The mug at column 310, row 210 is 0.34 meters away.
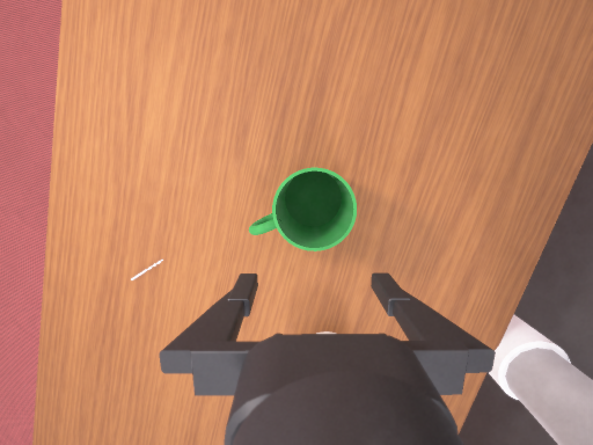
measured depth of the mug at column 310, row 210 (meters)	0.34
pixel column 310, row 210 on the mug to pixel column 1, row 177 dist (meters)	1.676
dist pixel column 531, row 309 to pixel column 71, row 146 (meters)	0.83
